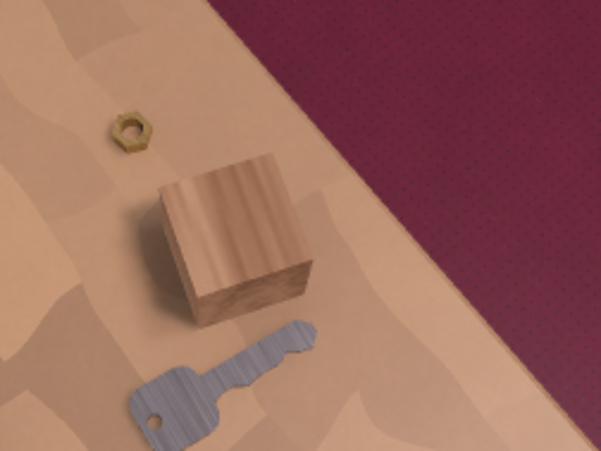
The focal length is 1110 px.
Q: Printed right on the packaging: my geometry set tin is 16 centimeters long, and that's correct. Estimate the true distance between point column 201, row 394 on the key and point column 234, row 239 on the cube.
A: 4.3 centimeters or so.
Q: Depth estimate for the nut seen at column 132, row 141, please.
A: Its depth is about 30.1 centimeters.
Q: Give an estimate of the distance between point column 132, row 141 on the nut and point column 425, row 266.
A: Just about 8.6 centimeters.
